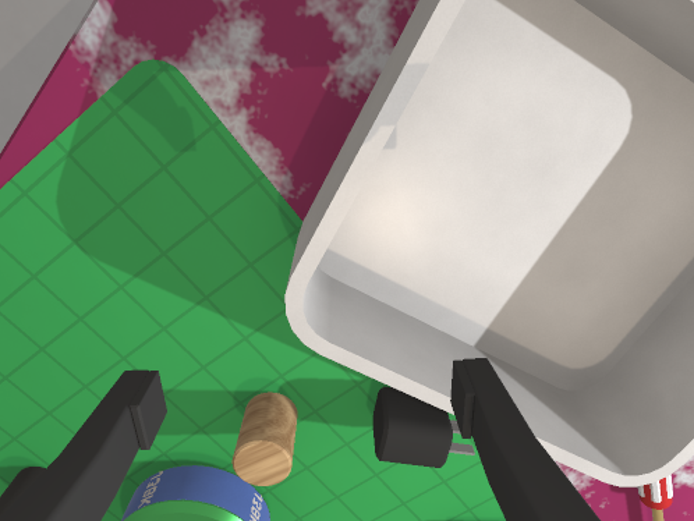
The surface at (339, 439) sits 29.5 centimetres from the camera.
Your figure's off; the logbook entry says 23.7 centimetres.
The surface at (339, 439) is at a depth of 23.7 centimetres.
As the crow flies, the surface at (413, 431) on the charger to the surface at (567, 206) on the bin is 10.4 centimetres.
